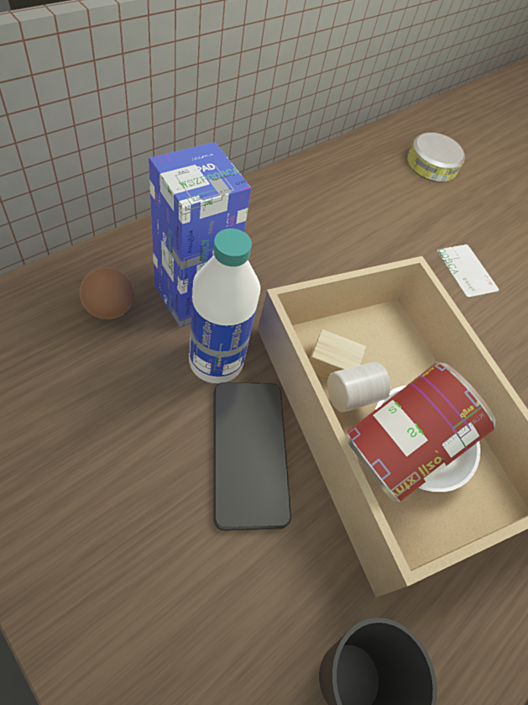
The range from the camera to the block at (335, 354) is 54.8 centimeters.
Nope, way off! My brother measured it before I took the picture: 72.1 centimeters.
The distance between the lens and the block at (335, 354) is 72.1 centimeters.
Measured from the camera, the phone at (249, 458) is 66 centimeters away.
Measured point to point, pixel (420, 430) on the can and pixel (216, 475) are 25.9 centimeters apart.
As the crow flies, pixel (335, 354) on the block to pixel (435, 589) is 32 centimeters.
